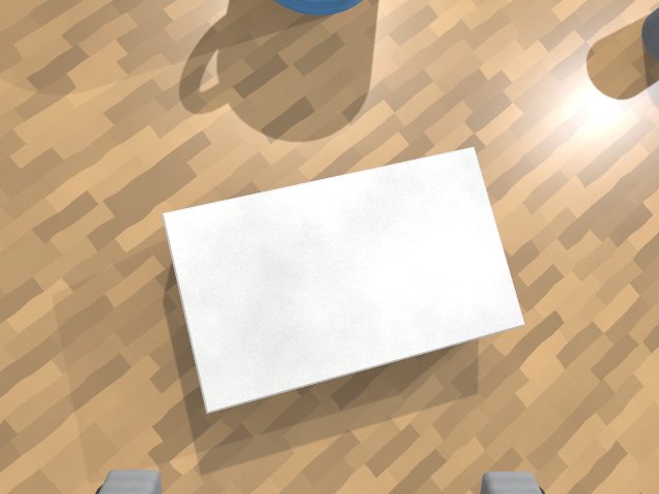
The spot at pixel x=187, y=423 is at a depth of 264 mm.
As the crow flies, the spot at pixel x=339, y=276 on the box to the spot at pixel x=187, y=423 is 105 mm.
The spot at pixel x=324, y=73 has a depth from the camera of 297 mm.
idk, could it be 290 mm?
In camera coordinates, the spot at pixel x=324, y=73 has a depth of 297 mm.
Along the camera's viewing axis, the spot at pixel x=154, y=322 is 268 mm out.
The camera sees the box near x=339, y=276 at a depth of 232 mm.
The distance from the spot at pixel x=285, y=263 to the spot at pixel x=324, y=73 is 121 mm.
